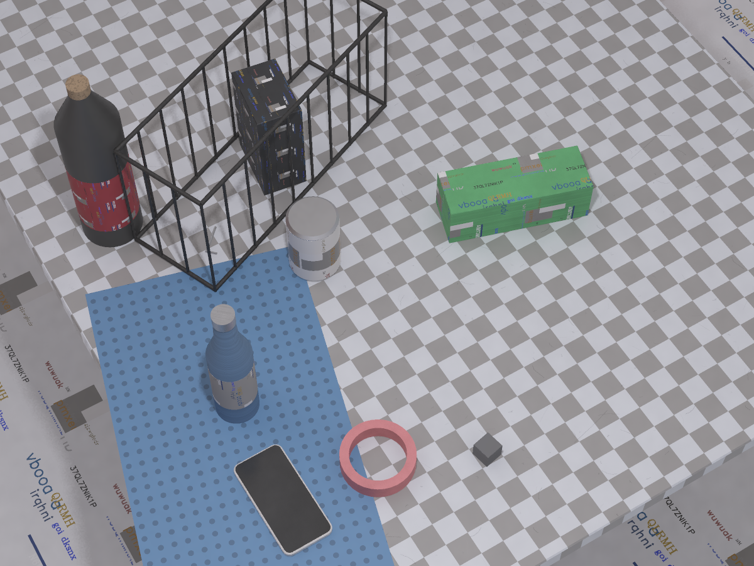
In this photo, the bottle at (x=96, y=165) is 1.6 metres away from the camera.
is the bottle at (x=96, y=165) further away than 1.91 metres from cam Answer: No.
